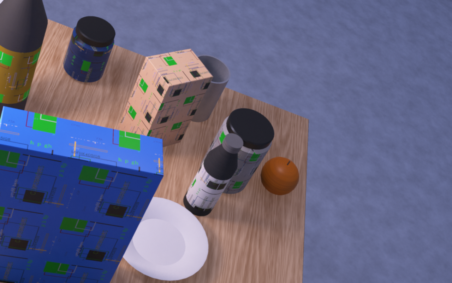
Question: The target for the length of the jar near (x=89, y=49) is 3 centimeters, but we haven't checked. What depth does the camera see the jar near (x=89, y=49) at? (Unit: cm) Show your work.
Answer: Physical span ~ 11.7 cm
Opposite edges: (79, 80), (100, 17)
Span in pixels = sqrt((100 - 79)**2 + (80 - 17)**2) = 66 px
Focal length ~ 720 px
Distance = focal length * physical span / span in pixels = 720 * 11.7 / 66 = 127.6 cm
